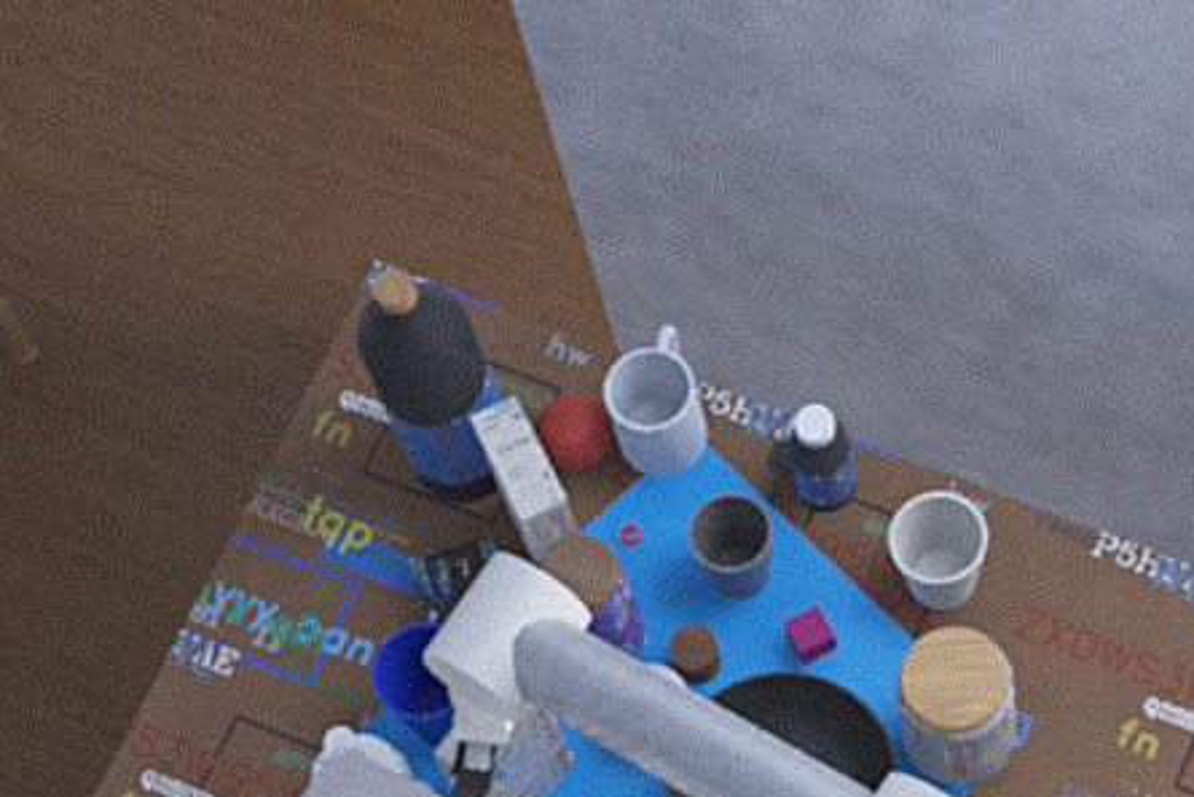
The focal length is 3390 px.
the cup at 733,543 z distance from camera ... 2.75 m
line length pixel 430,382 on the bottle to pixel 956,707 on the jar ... 0.47 m
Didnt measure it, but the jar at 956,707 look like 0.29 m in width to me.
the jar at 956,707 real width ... 0.09 m
